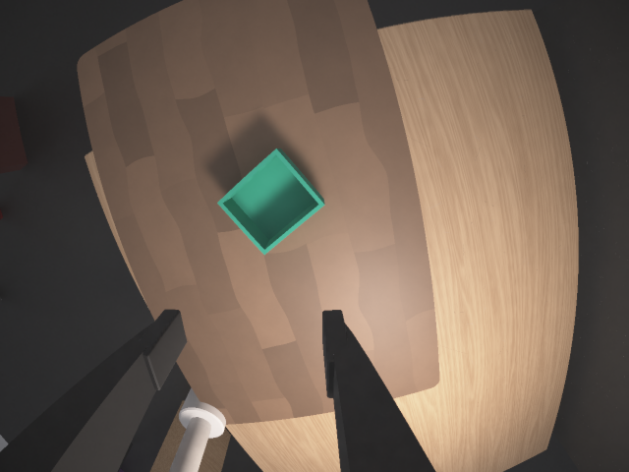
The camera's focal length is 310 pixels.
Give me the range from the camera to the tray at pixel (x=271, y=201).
38.6 cm
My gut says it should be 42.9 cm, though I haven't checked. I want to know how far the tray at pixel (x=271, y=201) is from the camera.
38.6 cm
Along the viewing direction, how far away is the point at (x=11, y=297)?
124.3 cm
